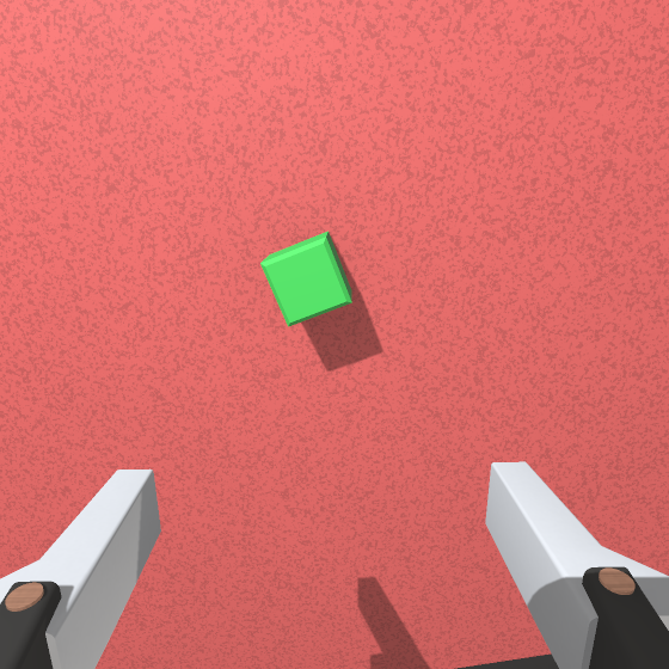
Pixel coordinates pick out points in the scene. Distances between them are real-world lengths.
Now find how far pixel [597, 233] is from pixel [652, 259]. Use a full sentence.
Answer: A string stretched from pixel [652, 259] to pixel [597, 233] would measure 1 inch.
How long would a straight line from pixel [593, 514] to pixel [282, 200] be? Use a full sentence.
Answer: The segment joining pixel [593, 514] and pixel [282, 200] has a length of 7.7 inches.
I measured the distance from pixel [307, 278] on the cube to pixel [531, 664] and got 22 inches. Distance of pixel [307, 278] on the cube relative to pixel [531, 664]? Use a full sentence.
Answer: Measured in 3D, the distance from pixel [307, 278] on the cube to pixel [531, 664] is 22 inches.
